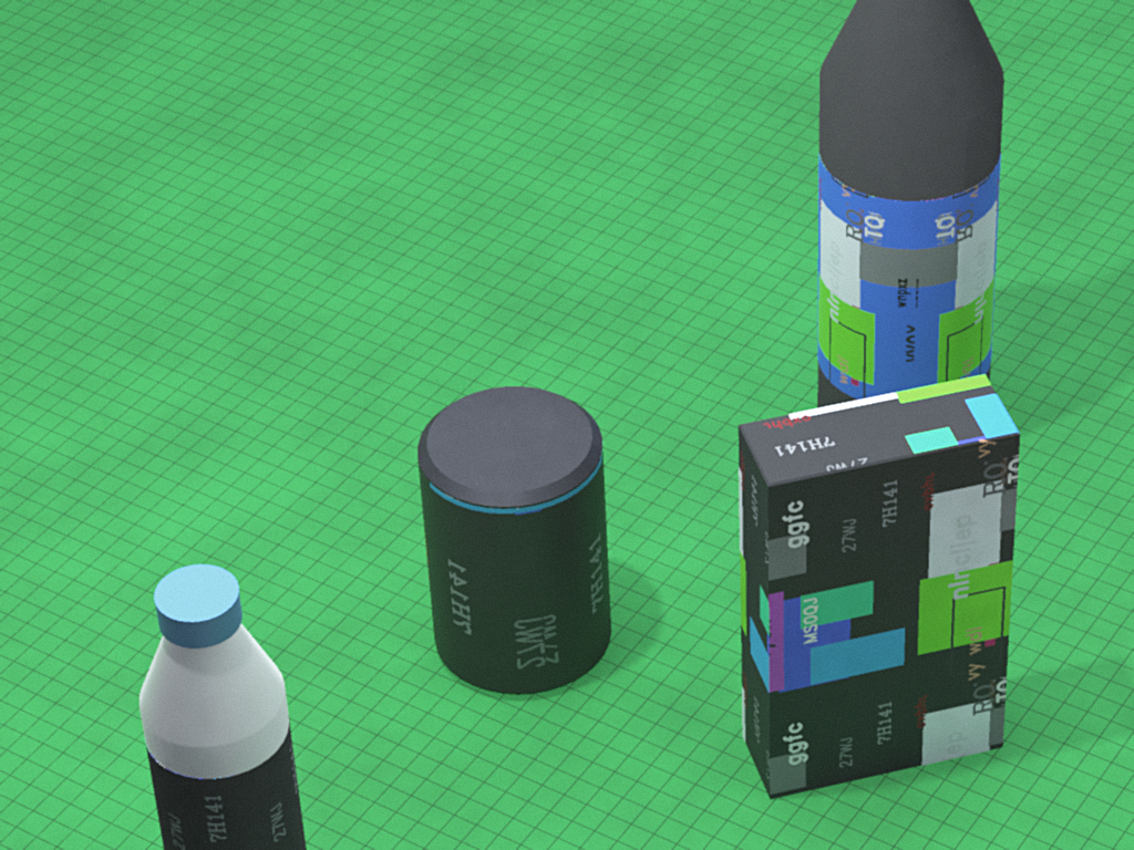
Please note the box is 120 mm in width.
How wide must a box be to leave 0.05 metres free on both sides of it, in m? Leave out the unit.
0.22
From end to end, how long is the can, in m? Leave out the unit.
0.15
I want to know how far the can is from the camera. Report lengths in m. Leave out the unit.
1.55
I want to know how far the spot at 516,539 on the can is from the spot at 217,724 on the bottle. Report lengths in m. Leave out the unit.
0.2
